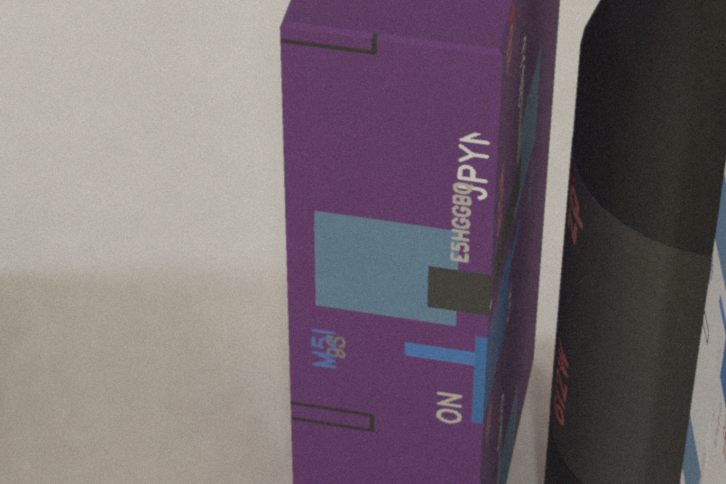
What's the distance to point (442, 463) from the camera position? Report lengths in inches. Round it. 18
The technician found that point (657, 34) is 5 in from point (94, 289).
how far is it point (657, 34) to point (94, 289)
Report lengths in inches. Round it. 5
